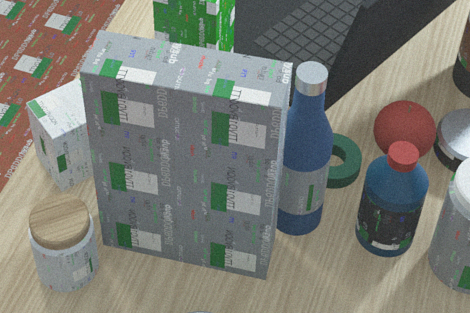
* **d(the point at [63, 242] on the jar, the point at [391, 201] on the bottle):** 13 in
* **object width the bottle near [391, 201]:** 2.4 in
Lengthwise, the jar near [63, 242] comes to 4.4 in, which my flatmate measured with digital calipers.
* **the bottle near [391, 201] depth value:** 37.9 in
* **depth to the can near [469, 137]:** 43.8 in
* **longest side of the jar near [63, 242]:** 4.4 in
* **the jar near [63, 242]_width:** 2.7 in
